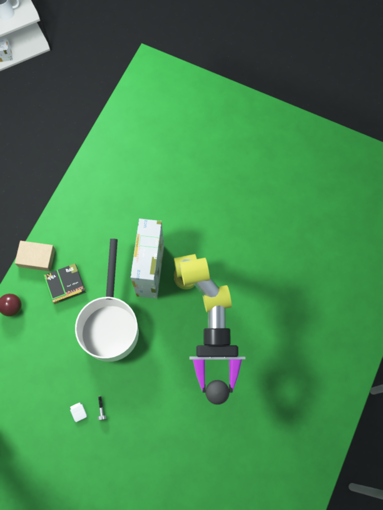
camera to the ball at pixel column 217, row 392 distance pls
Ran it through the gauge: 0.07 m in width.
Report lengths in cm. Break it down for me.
Actual span = 7.0 cm (as stated)
Opposite edges: (205, 392), (229, 392)
Apparent span = 229 - 205 = 24 px
Focal length ≈ 600 px
Distance = focal length × actual span / apparent span = 600 × 7.0 / 24 = 175.0 cm
